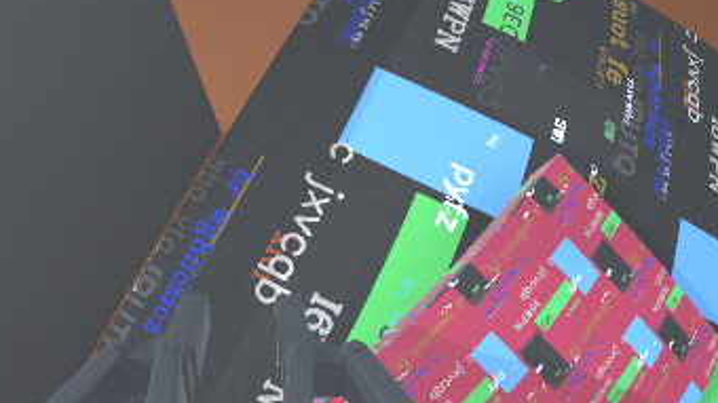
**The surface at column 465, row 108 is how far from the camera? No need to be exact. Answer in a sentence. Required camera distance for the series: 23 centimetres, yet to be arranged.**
It's about 26 centimetres away.

